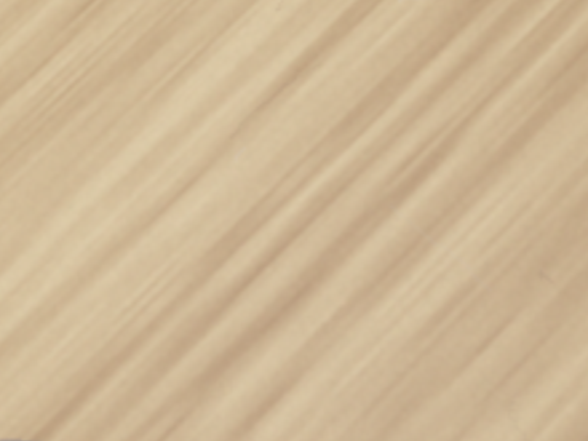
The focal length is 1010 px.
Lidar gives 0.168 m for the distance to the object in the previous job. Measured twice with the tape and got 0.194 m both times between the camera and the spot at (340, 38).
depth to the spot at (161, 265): 0.181 m
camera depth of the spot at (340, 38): 0.194 m
